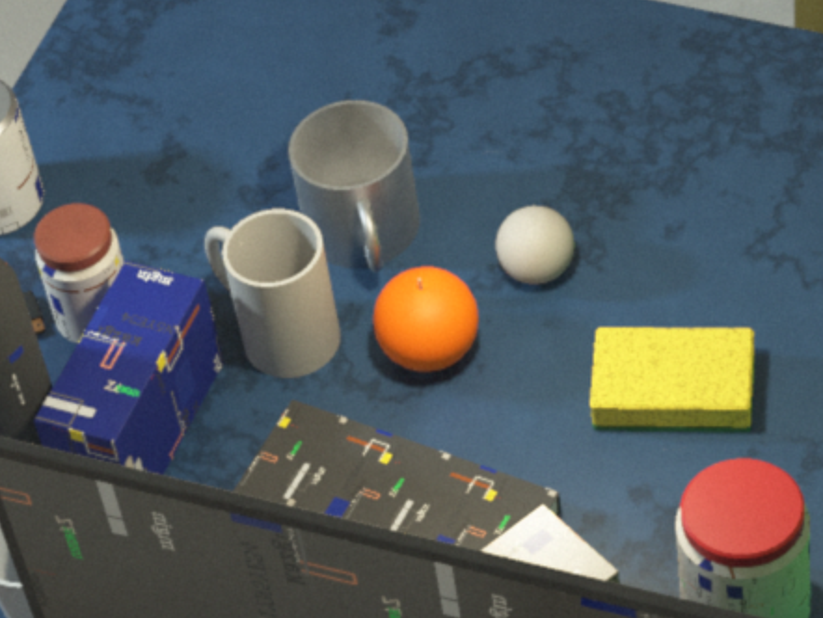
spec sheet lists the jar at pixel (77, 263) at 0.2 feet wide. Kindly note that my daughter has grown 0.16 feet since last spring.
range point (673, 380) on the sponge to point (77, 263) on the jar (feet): 1.5
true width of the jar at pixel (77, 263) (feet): 0.2
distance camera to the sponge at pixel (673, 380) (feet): 7.3
